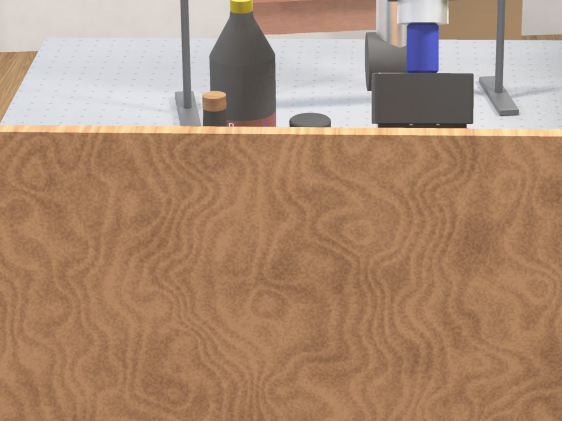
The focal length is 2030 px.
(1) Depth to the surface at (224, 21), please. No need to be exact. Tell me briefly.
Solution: 19 feet.
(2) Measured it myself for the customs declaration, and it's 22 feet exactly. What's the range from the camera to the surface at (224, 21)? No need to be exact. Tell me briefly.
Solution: 22 feet from the camera.
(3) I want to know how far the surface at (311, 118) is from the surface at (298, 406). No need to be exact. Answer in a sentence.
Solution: I get 3 feet.
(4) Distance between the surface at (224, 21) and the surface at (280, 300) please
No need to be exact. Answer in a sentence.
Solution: It comes to 14 feet.
